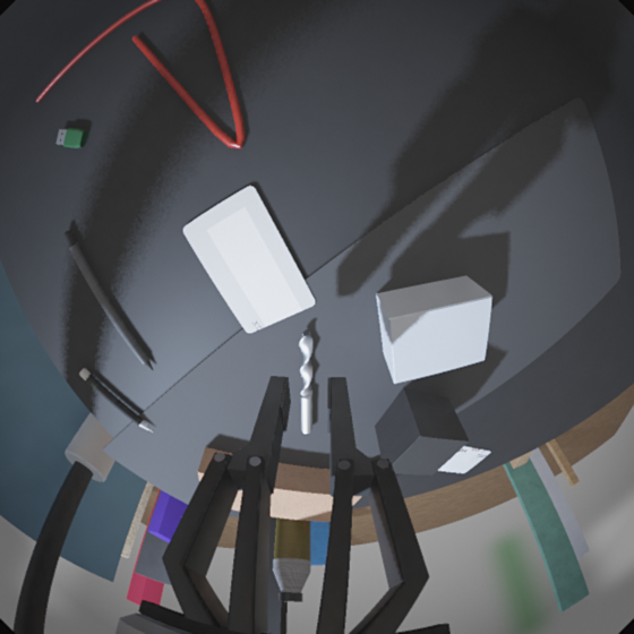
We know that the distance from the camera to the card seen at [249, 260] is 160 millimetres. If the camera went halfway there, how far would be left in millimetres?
80 millimetres.
